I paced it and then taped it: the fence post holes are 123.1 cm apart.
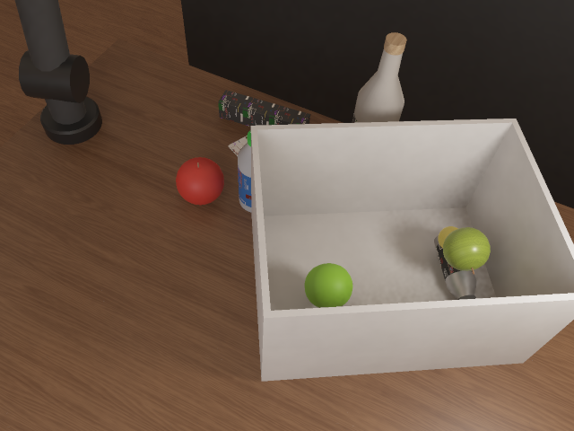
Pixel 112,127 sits 106.2 cm from the camera.
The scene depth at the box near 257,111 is 104.5 cm.
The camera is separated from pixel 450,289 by 86.1 cm.
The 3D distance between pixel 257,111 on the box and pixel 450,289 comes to 48.6 cm.
